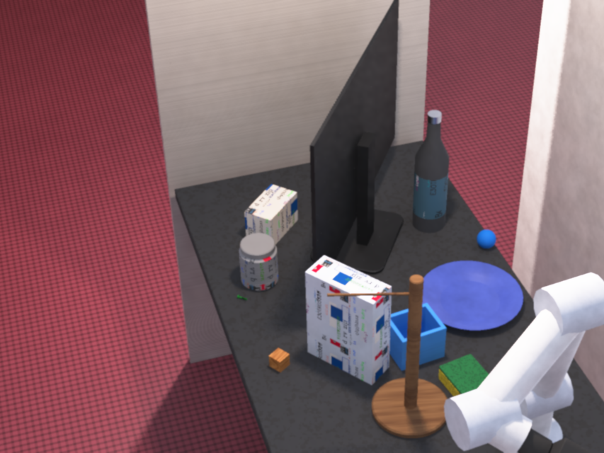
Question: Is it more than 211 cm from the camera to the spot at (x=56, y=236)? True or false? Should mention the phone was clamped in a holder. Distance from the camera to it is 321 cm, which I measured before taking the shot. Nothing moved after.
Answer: true

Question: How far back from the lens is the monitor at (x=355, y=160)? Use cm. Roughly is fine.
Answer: It's 214 cm away.

